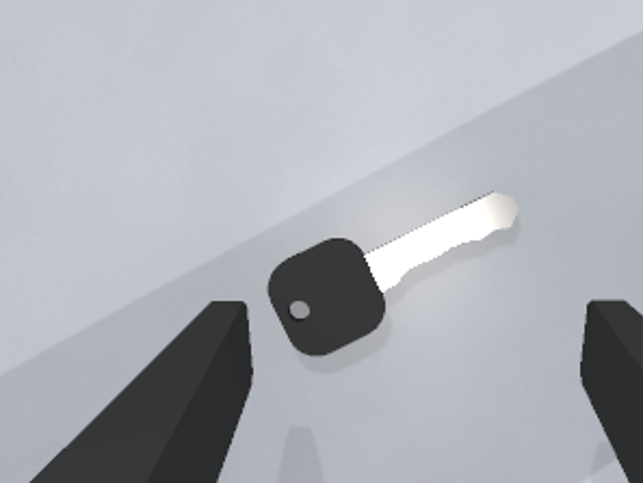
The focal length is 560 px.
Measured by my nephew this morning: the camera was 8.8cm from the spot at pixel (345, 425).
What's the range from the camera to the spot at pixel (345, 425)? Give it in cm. 8.8cm.
